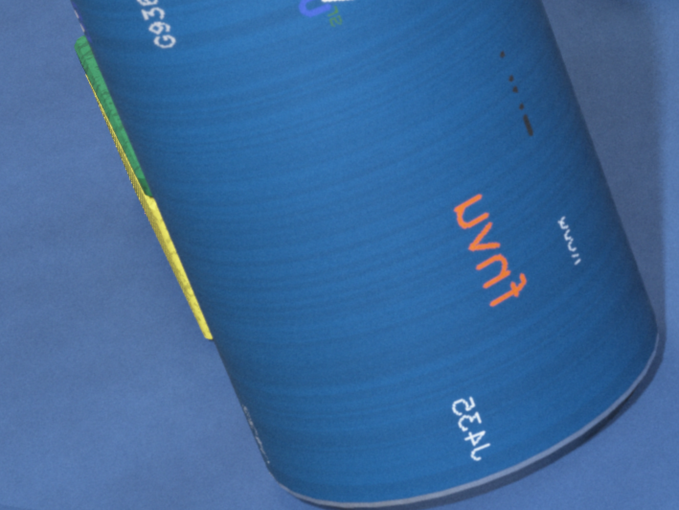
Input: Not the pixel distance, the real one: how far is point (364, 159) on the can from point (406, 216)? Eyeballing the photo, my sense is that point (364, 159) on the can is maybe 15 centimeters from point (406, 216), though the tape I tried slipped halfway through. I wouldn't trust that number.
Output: It's about 1.2 centimeters.
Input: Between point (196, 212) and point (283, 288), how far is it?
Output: Roughly 1.9 centimeters in a straight line.
